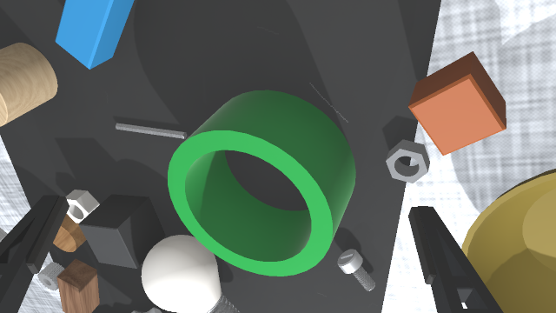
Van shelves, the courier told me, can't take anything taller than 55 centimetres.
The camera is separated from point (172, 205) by 34 centimetres.
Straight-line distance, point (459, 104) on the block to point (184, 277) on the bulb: 21 centimetres.
